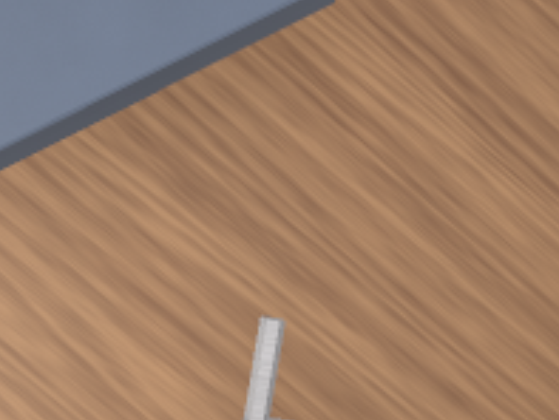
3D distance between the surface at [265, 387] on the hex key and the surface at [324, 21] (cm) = 11
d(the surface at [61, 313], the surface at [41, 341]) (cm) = 1
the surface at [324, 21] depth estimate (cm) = 24
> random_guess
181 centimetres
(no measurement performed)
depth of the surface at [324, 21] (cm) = 24
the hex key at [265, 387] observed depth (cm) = 22
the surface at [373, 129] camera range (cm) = 24
